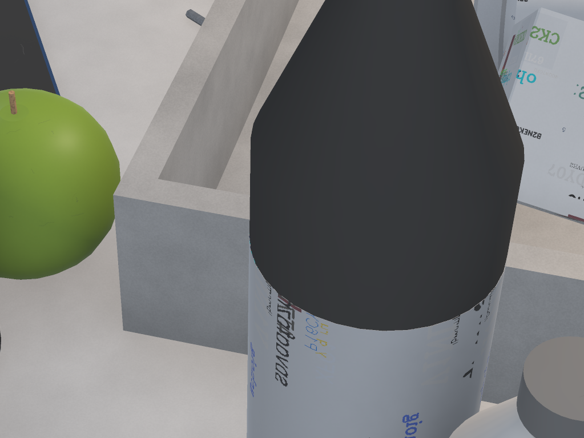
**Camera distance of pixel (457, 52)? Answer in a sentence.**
Pixel (457, 52) is at a depth of 34.8 cm.

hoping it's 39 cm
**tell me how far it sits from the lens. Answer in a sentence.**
Along the camera's viewing axis, pixel (457, 52) is 34.8 cm out.

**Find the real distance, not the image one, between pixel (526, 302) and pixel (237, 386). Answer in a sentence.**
The 3D distance between pixel (526, 302) and pixel (237, 386) comes to 12.4 cm.

